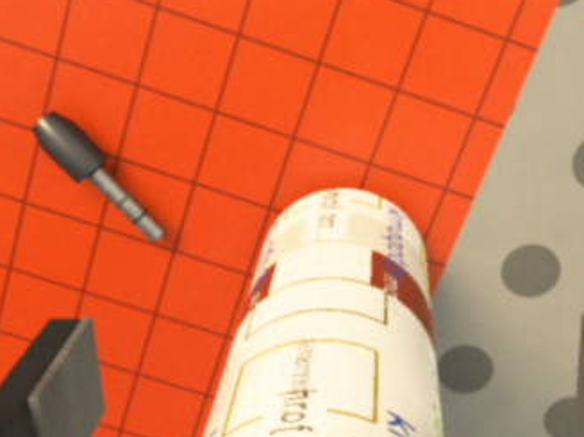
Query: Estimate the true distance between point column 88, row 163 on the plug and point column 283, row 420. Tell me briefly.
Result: The distance is about 13.2 cm.
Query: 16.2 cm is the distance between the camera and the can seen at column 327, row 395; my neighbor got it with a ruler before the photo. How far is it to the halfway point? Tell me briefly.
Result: It works out to 8.1 cm.
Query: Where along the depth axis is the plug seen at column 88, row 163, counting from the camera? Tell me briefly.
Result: 25.8 cm from the camera.
